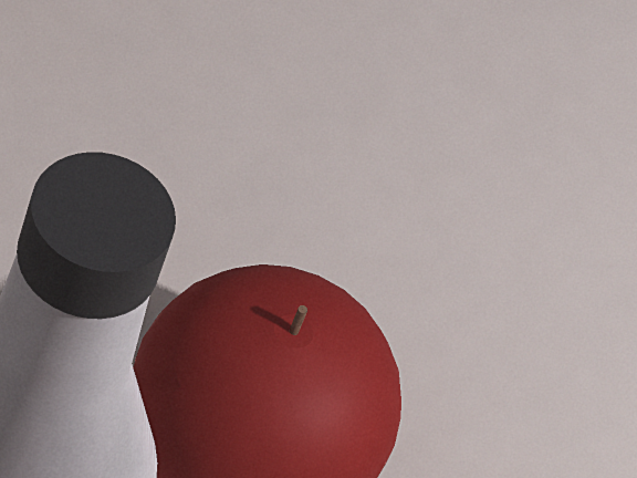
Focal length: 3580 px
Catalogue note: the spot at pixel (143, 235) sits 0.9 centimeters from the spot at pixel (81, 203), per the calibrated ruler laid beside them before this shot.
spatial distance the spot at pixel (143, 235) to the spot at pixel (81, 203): 0.9 centimeters
